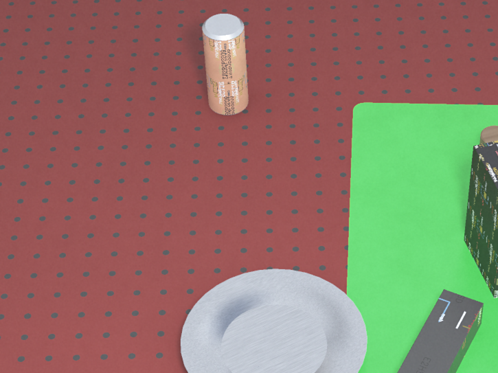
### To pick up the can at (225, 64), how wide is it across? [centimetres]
5 centimeters

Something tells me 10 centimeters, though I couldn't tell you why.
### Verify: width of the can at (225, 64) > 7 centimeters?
no

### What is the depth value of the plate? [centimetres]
154 centimeters

